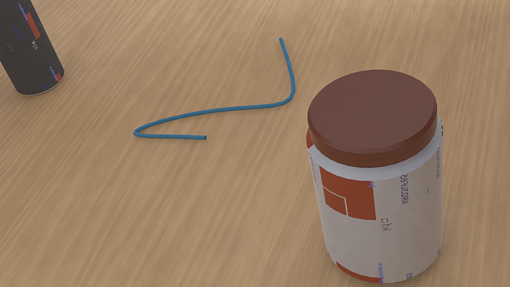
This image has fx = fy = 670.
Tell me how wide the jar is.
77 millimetres
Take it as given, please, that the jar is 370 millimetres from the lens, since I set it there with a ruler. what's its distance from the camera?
370 millimetres
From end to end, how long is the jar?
137 millimetres
